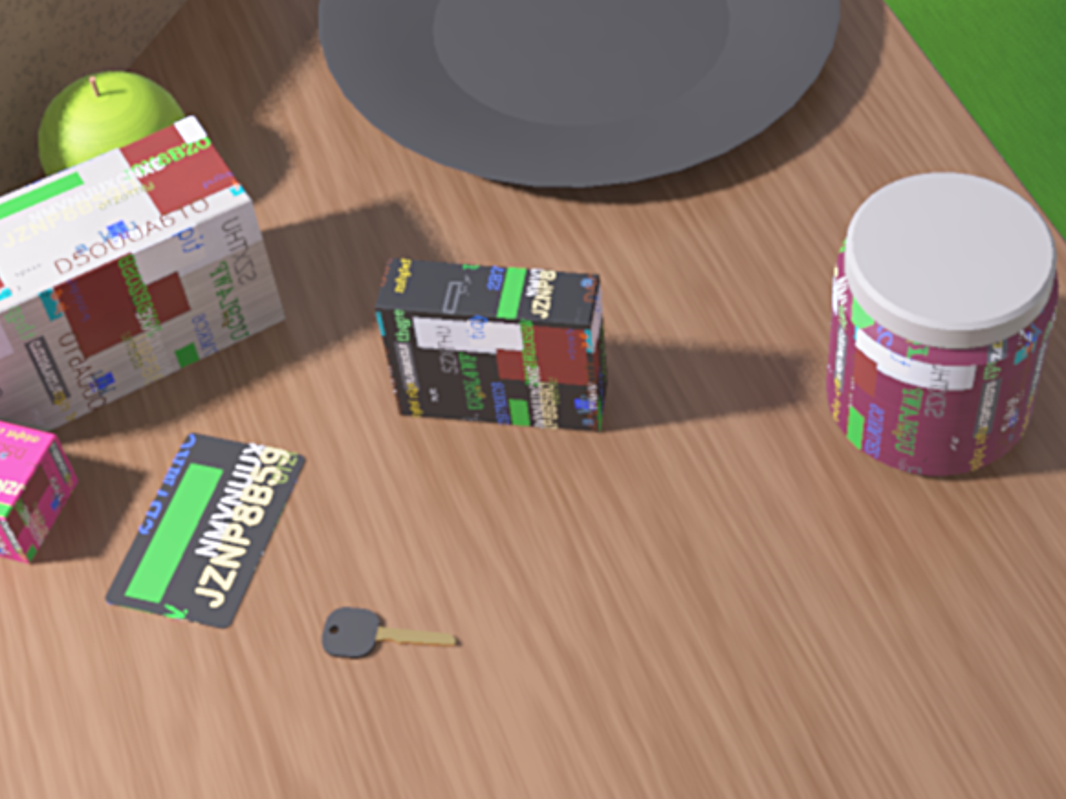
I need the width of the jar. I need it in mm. approximately 84 mm
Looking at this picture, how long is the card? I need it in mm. approximately 83 mm
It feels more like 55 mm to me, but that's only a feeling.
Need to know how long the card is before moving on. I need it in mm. approximately 83 mm
